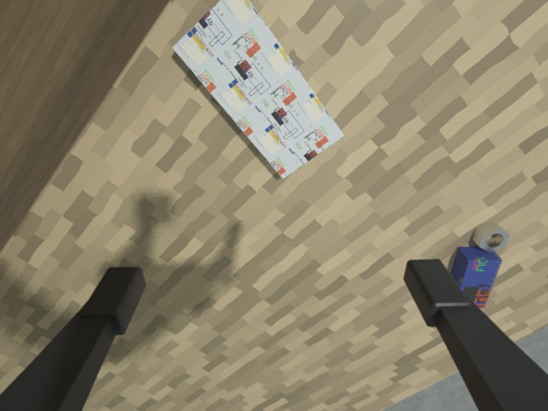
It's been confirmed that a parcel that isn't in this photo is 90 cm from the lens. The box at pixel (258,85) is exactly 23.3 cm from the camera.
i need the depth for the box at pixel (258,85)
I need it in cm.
23.3
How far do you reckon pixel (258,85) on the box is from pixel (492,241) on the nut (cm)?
25.1
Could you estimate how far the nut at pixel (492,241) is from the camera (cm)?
30.7
